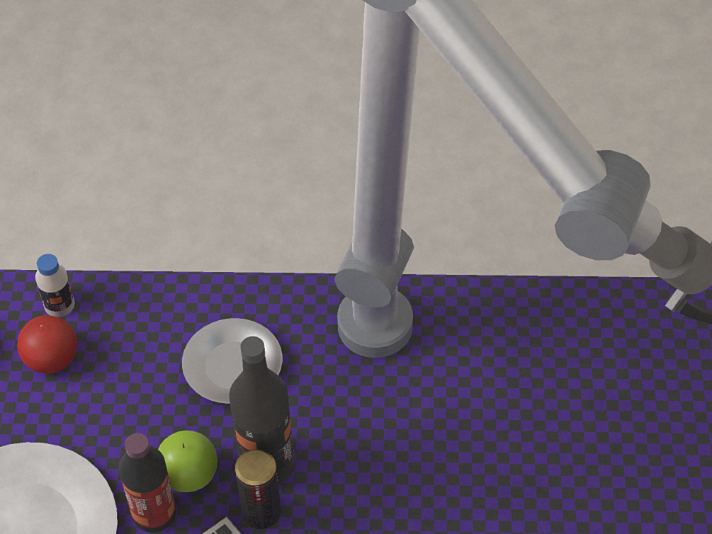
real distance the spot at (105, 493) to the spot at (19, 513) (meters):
0.12
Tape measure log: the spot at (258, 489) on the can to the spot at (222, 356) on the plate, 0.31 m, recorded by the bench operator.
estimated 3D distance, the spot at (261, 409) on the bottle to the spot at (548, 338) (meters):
0.51
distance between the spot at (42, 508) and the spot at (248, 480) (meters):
0.32
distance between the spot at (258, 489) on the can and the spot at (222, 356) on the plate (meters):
0.31
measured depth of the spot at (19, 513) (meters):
2.25
